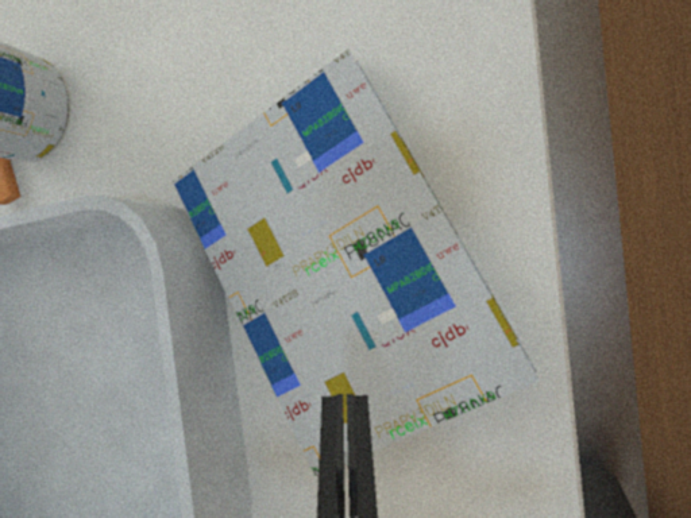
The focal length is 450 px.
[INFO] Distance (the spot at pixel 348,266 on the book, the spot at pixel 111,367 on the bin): 18.9 cm
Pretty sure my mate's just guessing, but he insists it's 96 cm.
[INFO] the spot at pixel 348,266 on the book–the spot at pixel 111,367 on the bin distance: 18.9 cm
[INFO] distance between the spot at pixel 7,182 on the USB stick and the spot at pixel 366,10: 28.1 cm
